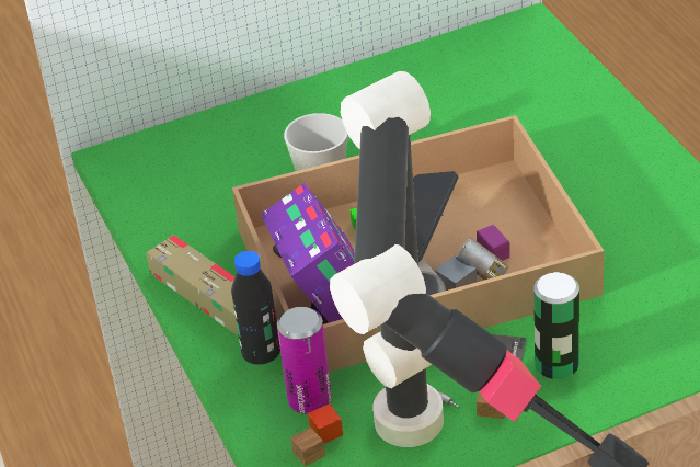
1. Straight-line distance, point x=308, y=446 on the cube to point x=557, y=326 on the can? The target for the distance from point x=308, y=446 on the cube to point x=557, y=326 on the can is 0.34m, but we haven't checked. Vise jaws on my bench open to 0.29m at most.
0.32m.
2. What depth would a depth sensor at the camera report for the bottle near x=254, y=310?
2.15m.
